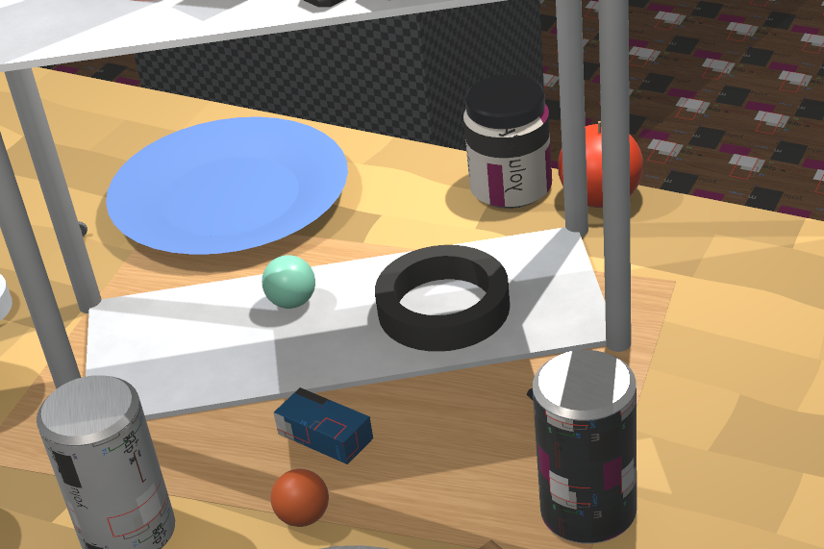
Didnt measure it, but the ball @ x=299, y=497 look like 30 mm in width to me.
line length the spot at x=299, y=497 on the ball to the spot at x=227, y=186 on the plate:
441 mm.
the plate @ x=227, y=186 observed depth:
1361 mm.
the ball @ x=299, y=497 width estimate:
39 mm.
